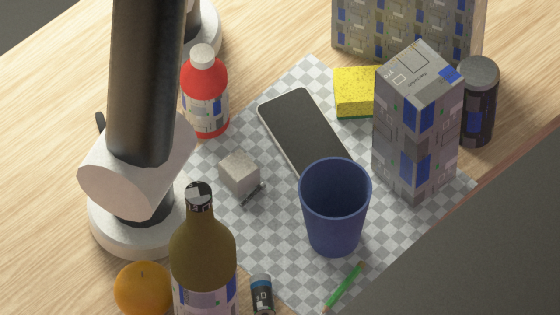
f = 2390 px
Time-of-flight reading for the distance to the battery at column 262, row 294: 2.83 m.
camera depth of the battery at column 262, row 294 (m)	2.83
